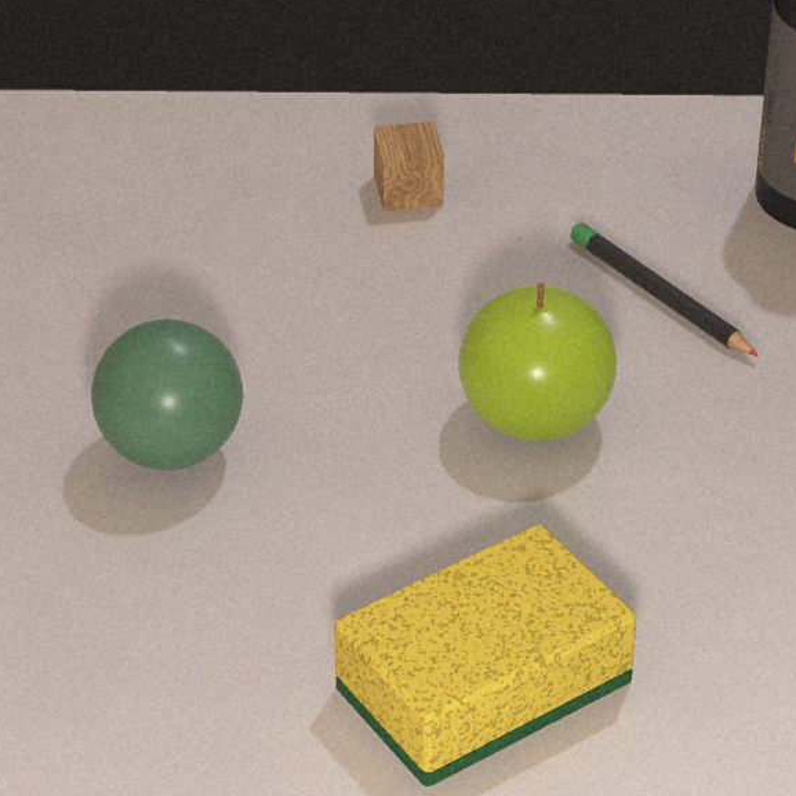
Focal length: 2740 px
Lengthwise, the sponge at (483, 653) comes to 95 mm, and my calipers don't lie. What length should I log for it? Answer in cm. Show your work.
Real size = 9.5 cm (from the question)
So the length is 9.5 cm.
